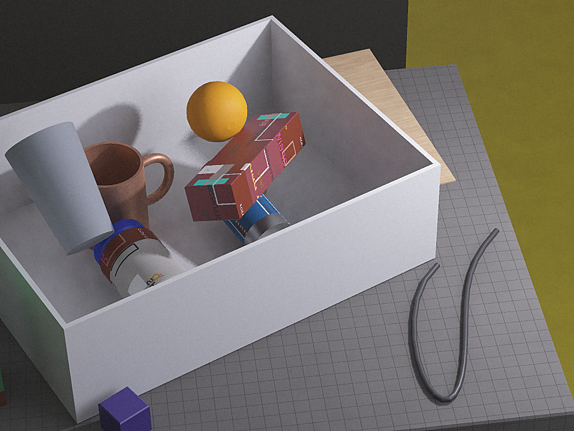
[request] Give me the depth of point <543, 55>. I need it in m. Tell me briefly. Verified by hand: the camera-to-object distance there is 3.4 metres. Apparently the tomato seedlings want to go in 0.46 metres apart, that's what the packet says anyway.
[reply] Depth: 3.4 metres.
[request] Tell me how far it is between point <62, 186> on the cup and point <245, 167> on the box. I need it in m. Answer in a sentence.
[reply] I get 0.17 metres.
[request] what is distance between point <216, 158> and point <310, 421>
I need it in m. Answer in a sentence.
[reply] It comes to 0.28 metres.
